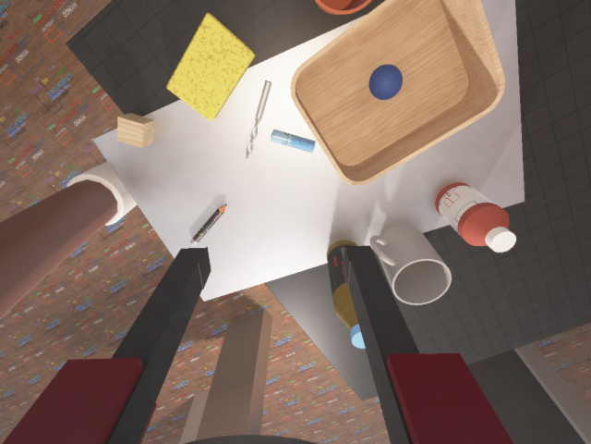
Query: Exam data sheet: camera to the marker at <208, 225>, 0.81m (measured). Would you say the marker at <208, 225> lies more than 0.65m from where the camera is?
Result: yes
